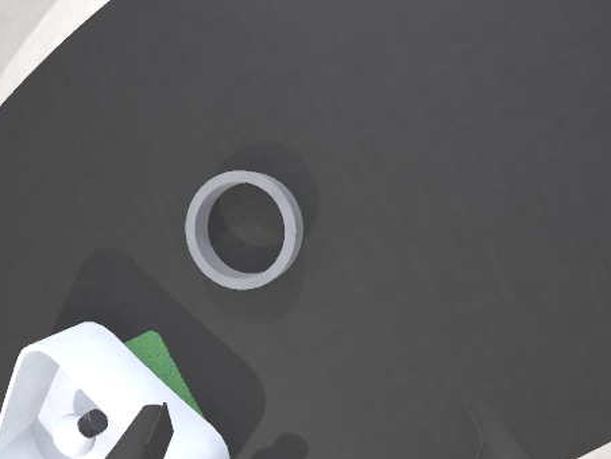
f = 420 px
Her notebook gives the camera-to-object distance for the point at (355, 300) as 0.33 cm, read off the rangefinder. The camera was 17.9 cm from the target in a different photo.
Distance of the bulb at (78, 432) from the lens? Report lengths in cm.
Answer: I'd estimate 36.7 cm.
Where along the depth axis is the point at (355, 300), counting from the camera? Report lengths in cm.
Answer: Roughly 33.3 cm. The 0.33 cm figure must have the wrong number or unit.
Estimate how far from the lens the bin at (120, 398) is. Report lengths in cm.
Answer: 32.6 cm or so.
